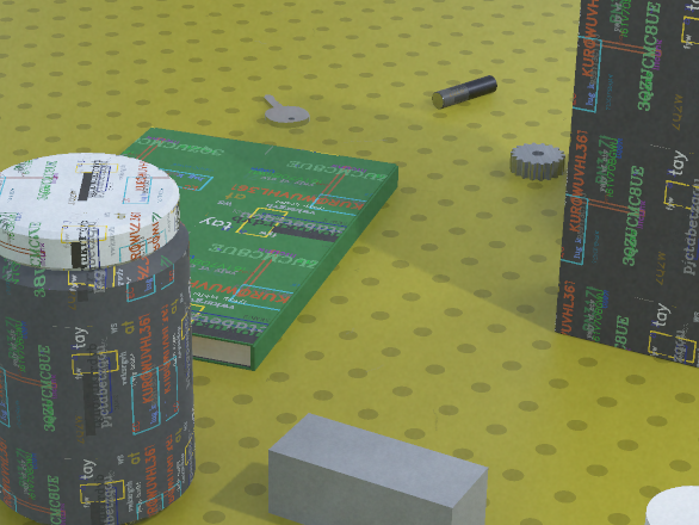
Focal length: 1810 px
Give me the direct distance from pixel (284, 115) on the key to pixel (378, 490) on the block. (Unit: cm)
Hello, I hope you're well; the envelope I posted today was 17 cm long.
41.8
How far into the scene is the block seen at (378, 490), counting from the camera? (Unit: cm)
65.7
